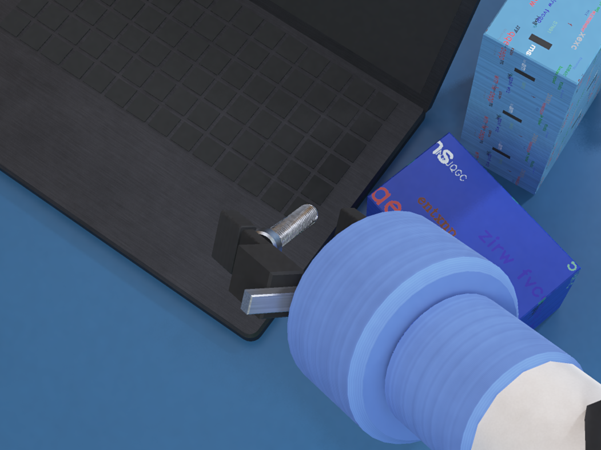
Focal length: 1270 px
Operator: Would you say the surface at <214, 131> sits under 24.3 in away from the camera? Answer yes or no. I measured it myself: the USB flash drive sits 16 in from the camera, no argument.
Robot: no
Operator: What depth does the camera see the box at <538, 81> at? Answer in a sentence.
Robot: It's 28.4 in away.
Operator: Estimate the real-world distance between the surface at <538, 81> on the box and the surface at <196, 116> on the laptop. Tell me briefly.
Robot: 9.9 in or so.
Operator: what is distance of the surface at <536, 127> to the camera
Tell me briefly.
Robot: Approximately 30.2 in.
